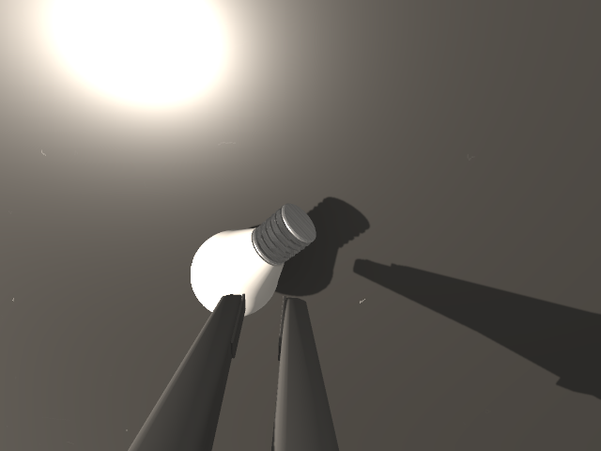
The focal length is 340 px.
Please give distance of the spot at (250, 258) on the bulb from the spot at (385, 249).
53 millimeters
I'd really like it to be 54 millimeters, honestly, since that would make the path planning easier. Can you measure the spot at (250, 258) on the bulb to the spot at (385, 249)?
53 millimeters
